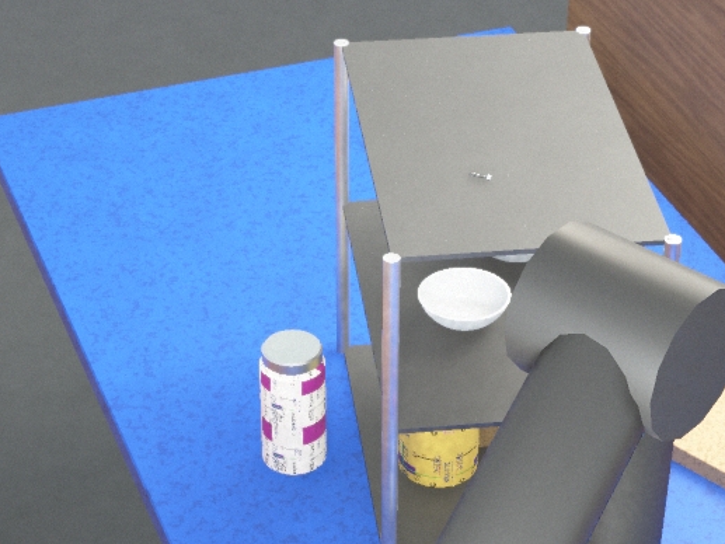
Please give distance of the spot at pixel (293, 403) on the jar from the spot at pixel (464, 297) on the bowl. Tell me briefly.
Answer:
Close to 20 cm.
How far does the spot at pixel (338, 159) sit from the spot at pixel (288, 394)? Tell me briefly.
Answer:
26 cm
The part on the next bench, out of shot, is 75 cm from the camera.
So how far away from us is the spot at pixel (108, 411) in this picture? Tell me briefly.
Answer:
230 cm from the camera.
